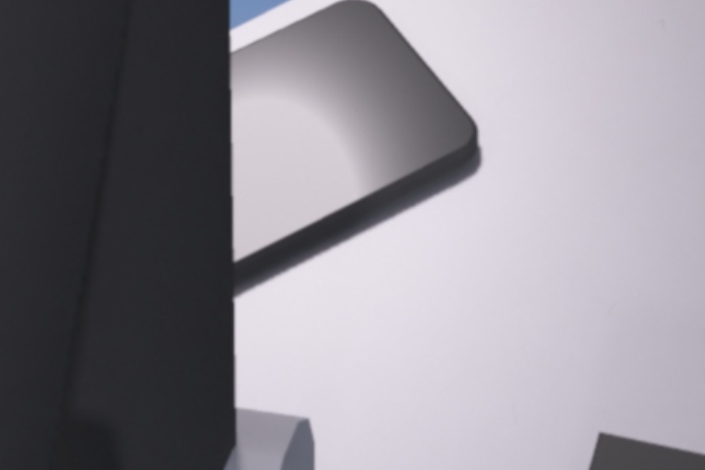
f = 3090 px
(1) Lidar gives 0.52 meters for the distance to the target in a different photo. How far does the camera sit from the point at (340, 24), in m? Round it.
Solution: The point at (340, 24) sits about 1.02 meters away.
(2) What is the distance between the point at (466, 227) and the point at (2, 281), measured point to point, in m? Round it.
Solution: I get 0.36 meters.
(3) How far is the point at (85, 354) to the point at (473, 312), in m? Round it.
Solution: Estimated: 0.26 meters.
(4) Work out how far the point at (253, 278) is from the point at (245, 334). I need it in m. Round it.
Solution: They're about 0.02 meters apart.
